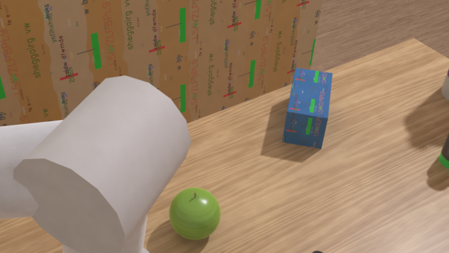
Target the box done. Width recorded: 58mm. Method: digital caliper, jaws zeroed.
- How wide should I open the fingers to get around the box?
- 58mm
